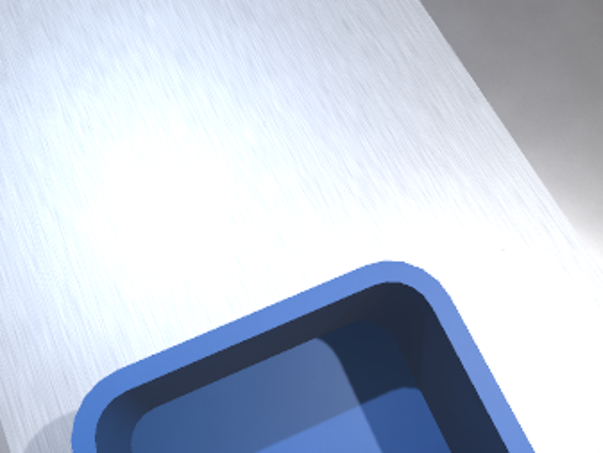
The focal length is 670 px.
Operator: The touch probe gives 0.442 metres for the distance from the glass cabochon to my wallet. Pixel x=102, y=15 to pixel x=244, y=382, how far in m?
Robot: 0.181 metres
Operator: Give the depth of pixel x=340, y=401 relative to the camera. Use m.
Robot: 0.254 metres
